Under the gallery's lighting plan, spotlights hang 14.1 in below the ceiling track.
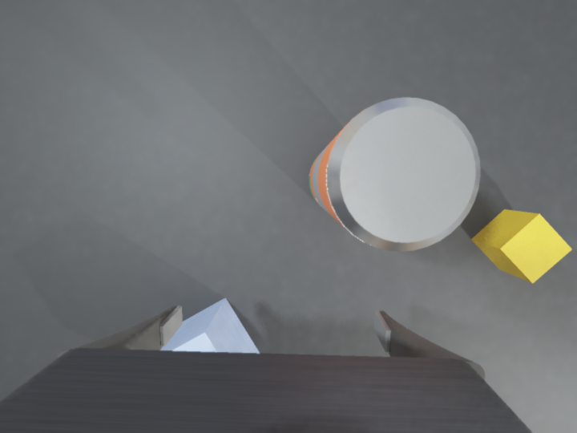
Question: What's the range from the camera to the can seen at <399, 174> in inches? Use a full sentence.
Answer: The camera is separated from the can seen at <399, 174> by 4 in.

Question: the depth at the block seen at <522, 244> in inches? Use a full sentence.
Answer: The block seen at <522, 244> sits 8 in from the camera.

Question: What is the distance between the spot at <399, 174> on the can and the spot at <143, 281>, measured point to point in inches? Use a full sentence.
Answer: The spot at <399, 174> on the can and the spot at <143, 281> are 8.8 in apart.

